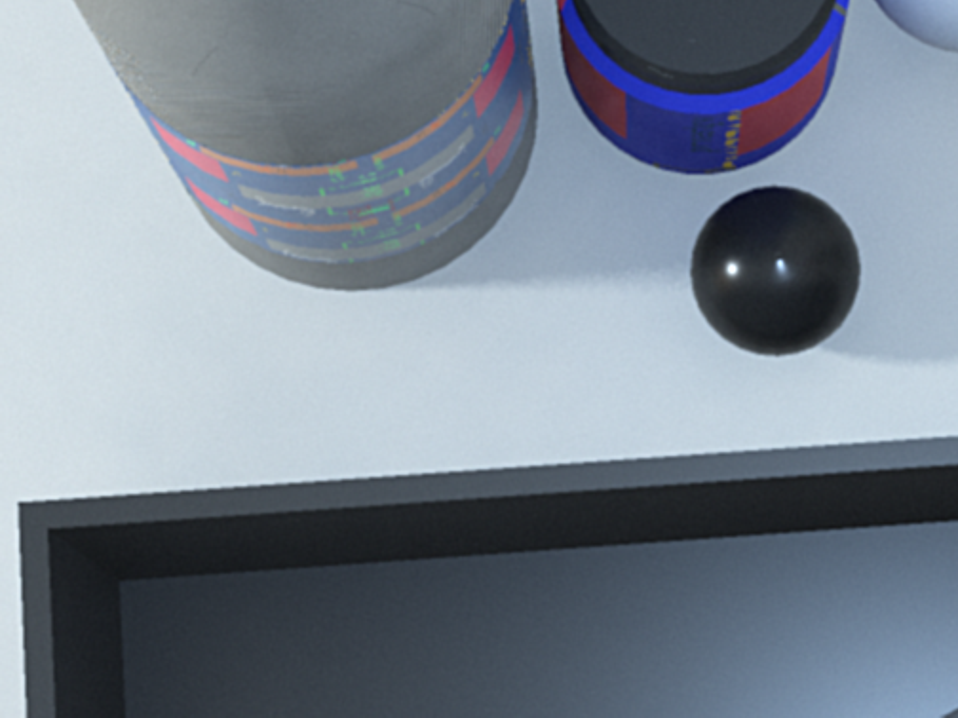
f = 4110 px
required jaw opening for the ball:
39 millimeters
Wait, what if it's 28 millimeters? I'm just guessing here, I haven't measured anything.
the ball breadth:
39 millimeters
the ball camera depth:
937 millimeters
